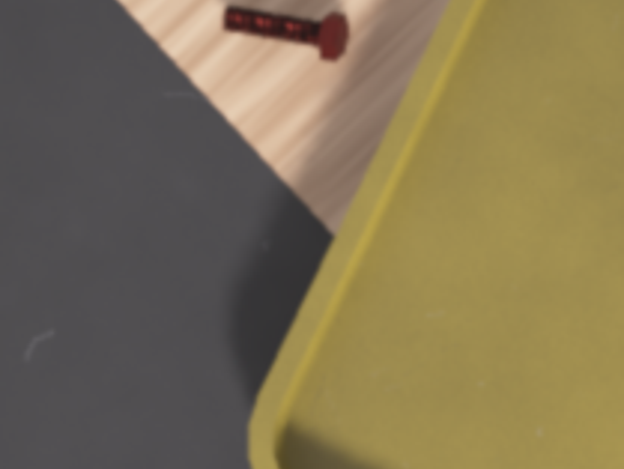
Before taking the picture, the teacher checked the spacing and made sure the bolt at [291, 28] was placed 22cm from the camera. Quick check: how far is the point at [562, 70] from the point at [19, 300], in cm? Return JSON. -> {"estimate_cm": 8}
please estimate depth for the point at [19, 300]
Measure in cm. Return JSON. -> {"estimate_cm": 23}
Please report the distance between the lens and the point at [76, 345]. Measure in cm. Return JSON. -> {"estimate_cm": 22.7}
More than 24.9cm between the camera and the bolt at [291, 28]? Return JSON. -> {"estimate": false}
